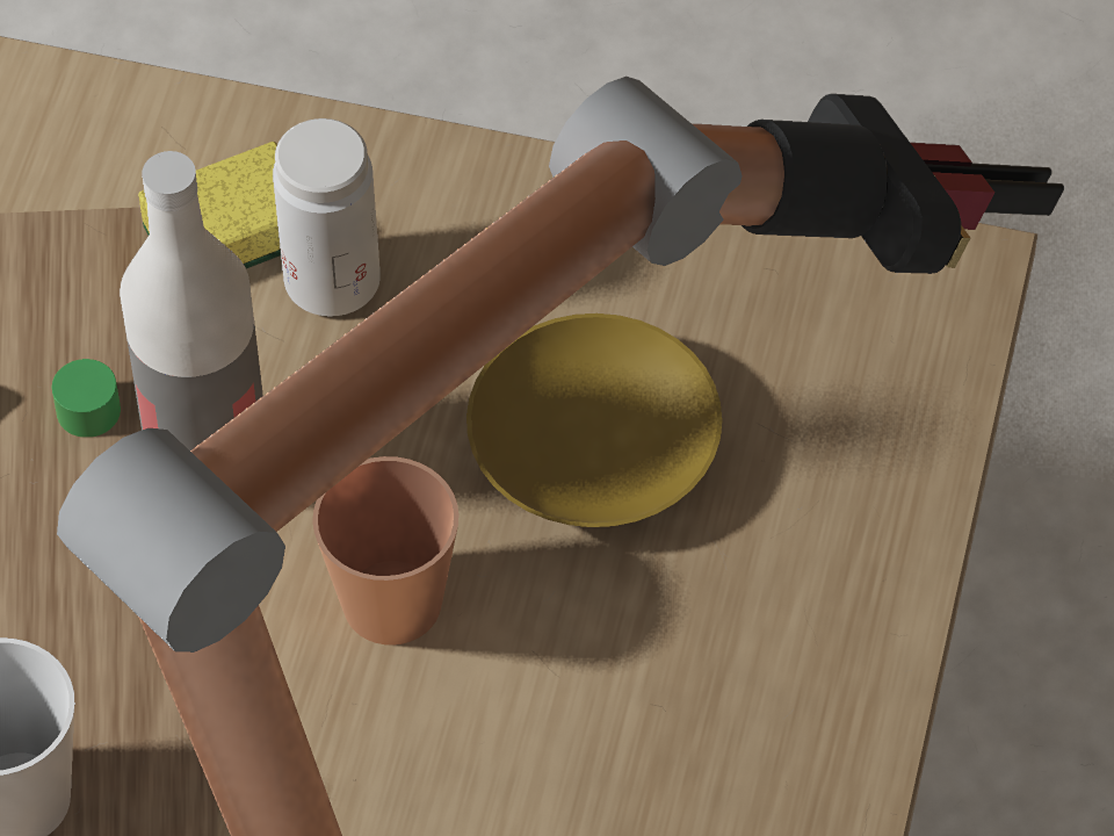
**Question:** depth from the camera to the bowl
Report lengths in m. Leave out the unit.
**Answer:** 2.68

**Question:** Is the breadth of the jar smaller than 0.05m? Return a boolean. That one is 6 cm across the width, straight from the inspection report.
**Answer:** False

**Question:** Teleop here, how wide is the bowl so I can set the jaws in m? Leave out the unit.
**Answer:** 0.16

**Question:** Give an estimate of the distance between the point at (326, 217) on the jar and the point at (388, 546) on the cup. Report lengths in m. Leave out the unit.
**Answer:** 0.2

